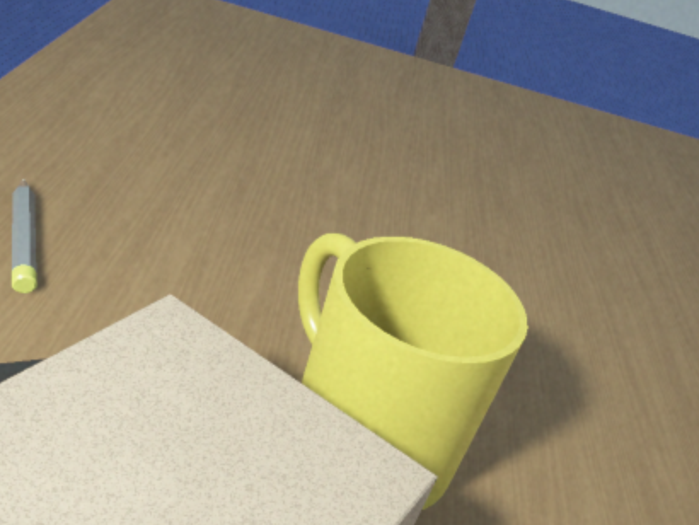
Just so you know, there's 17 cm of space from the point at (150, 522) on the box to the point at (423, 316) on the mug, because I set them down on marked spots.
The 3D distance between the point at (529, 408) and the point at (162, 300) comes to 20.5 cm.
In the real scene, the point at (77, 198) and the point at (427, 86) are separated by 41 cm, point to point.
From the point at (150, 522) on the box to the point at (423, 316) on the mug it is 17 cm.
